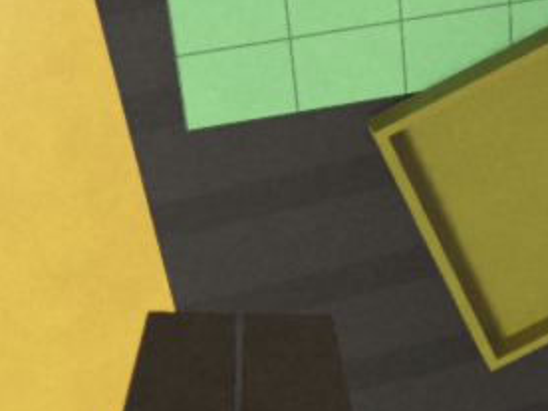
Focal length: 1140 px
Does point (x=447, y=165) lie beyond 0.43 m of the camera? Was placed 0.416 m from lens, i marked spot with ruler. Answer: no
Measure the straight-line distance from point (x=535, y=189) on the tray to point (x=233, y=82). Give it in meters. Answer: 0.122 m
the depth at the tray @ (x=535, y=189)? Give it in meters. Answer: 0.427 m
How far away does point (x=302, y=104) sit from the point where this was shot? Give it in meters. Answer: 0.399 m
